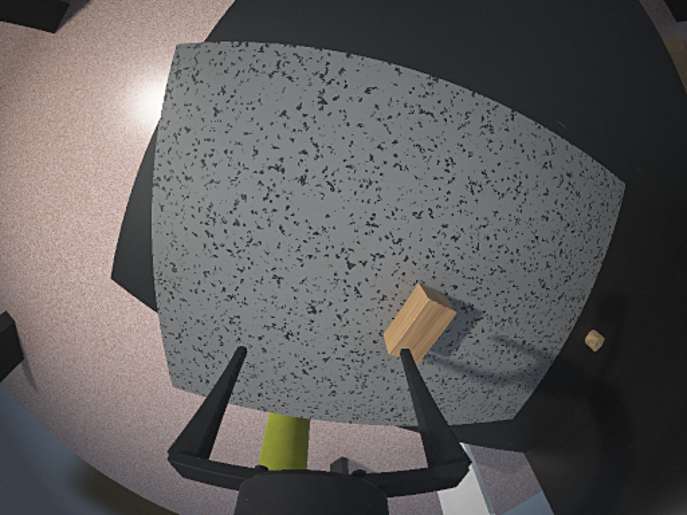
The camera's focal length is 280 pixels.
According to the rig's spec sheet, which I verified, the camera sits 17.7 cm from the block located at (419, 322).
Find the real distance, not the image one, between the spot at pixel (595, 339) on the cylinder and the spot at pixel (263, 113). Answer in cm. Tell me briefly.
It comes to 39.1 cm.
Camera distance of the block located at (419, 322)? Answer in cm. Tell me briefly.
That's 17.7 cm.
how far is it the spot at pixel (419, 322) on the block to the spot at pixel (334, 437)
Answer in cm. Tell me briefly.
I get 110.1 cm.
